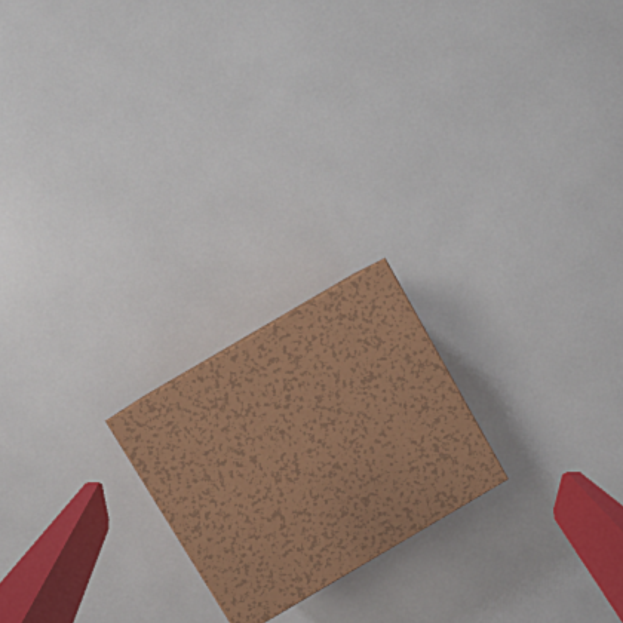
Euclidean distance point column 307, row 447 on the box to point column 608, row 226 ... 7 inches
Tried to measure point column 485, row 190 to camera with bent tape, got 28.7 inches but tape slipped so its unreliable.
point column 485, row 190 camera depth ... 9.3 inches
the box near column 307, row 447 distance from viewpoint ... 6.7 inches
